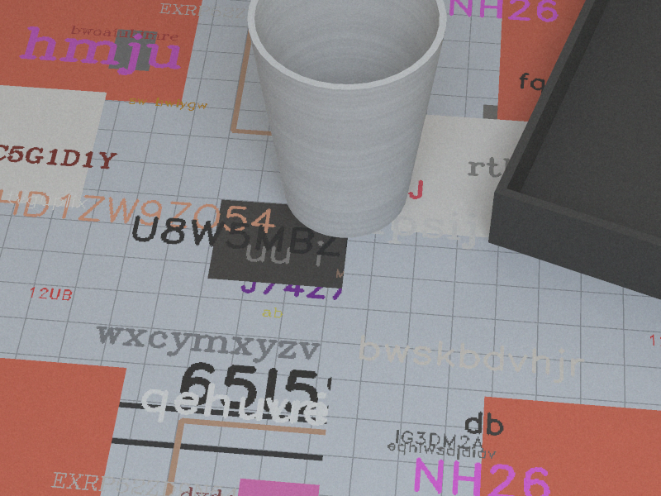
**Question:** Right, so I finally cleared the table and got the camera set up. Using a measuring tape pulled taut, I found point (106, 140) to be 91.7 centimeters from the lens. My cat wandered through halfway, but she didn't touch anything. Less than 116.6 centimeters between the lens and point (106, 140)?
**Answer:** yes

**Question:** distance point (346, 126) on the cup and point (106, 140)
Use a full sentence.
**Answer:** The direct distance between point (346, 126) on the cup and point (106, 140) works out to 19 centimeters.

